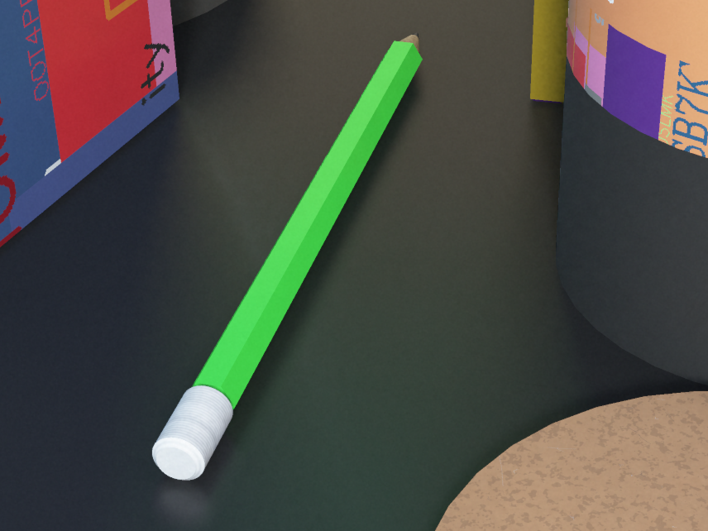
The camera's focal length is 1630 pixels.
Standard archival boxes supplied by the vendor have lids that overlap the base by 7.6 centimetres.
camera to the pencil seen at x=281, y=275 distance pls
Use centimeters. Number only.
26.6

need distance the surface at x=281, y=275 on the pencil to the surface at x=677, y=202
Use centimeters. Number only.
6.7

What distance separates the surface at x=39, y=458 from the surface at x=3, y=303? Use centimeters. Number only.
4.1

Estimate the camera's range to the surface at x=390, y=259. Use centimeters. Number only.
28.3

